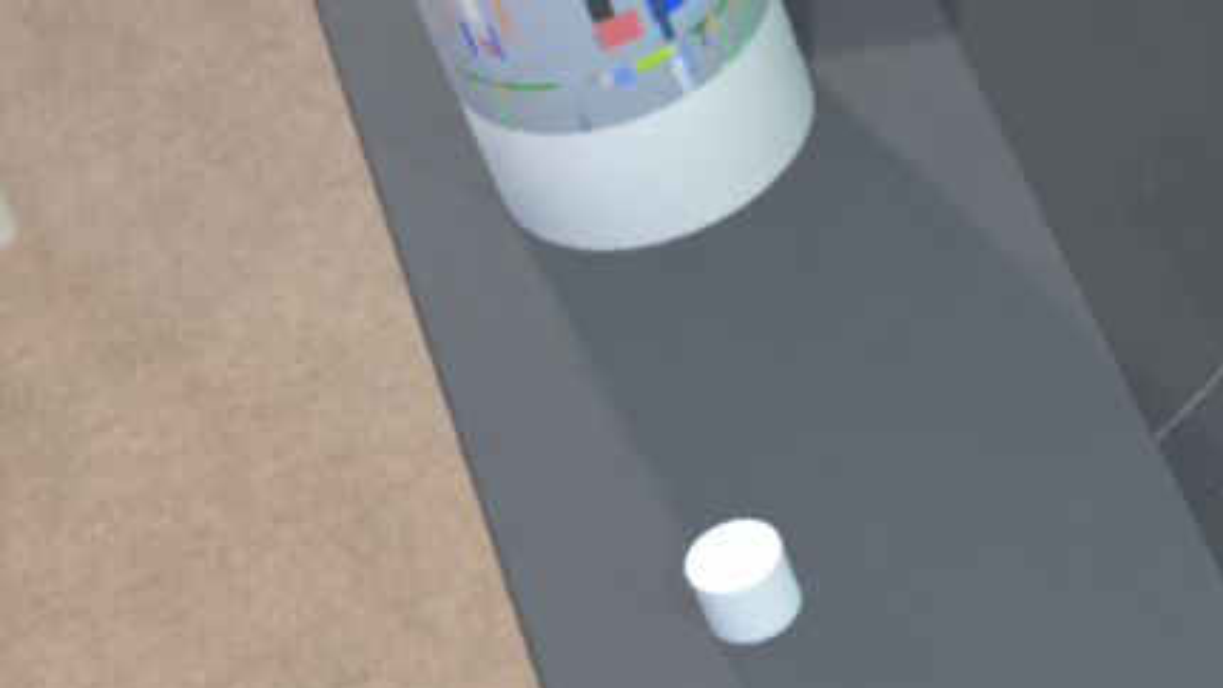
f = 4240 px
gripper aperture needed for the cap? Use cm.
It's about 2.2 centimeters across.
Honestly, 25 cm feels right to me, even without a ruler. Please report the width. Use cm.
Just about 2.2 centimeters.
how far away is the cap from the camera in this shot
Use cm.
It's roughly 98.3 centimeters from the lens.
